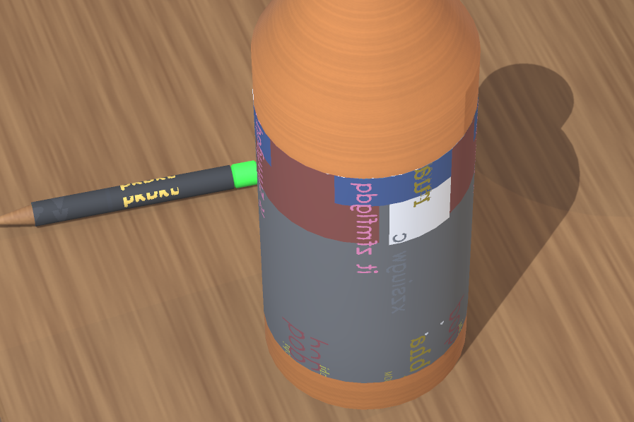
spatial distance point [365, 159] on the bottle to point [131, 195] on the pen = 6 in.
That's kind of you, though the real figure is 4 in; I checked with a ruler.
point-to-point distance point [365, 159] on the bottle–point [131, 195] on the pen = 4 in.
